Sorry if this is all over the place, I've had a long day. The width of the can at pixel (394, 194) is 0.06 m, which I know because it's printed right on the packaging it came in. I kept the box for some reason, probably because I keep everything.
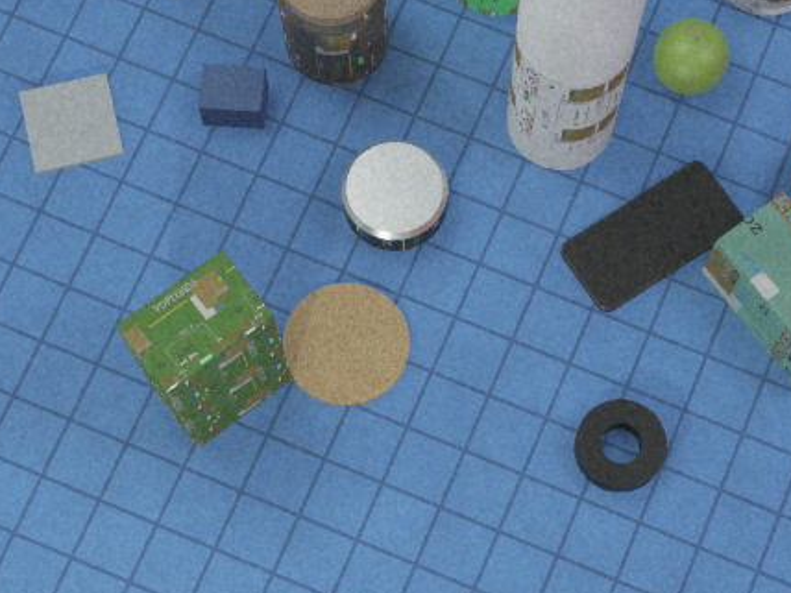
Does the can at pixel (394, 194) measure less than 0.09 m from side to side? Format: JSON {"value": true}
